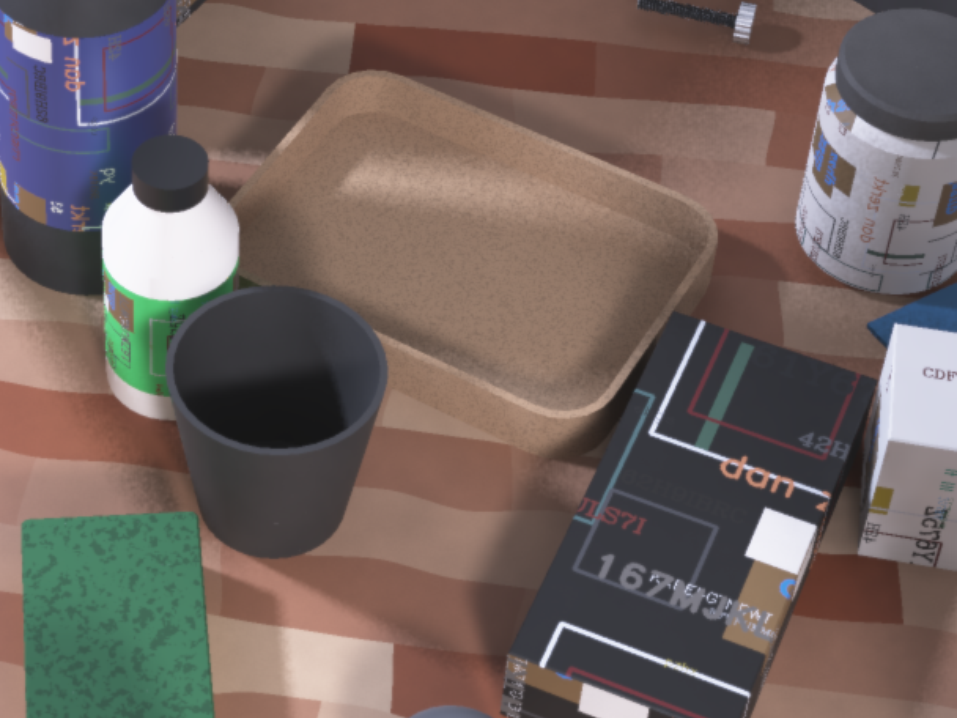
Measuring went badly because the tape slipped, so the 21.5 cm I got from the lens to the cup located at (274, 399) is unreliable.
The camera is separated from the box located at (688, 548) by 108.8 cm.
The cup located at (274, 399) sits 116 cm from the camera.
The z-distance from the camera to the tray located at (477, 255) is 124.5 cm.
